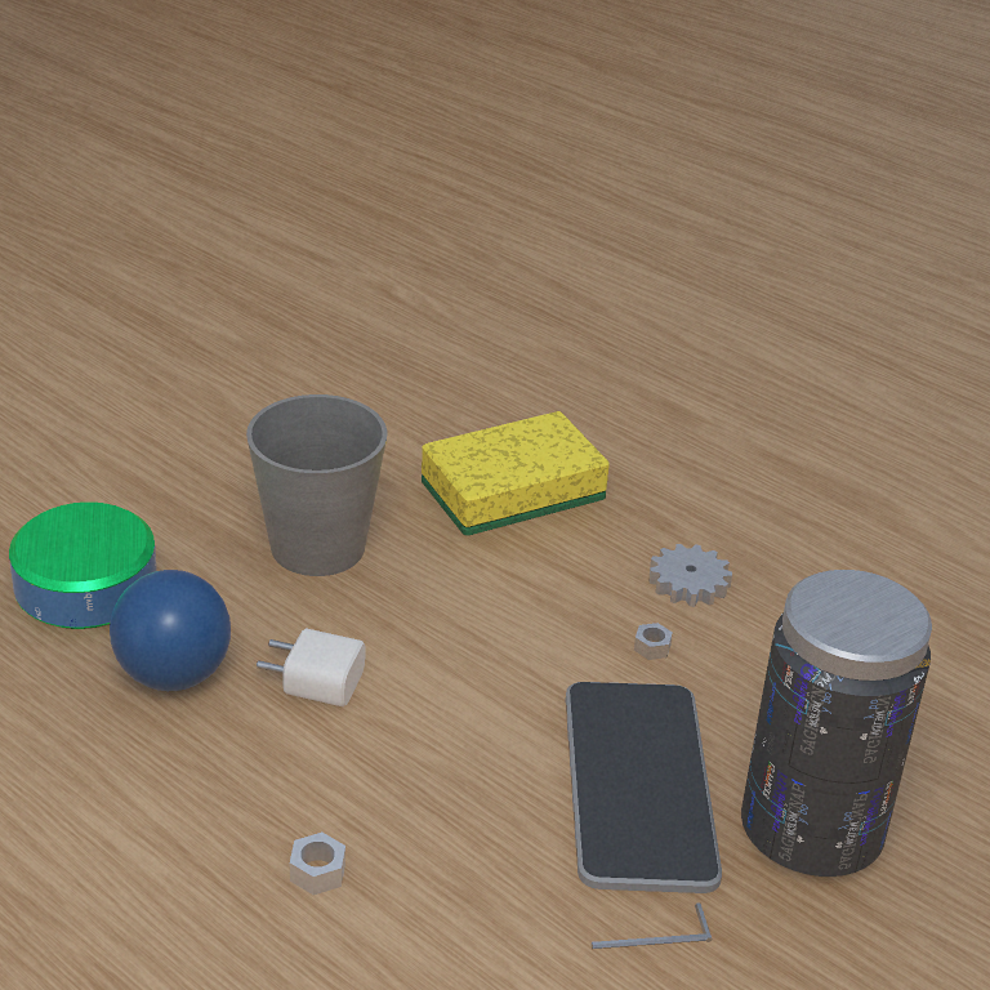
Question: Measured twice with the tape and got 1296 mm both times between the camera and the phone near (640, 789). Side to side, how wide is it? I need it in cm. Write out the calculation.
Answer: Depth = 129.6 cm, as given
Edges: (573, 792), (707, 783)
Size in pixels = sqrt((707 - 573)^2 + (792 - 783)^2) = 134 px
Focal length: about 1810 px
Actual size = depth * size in pixels / focal length = 129.6 * 134 / 1810 = 9.6 cm
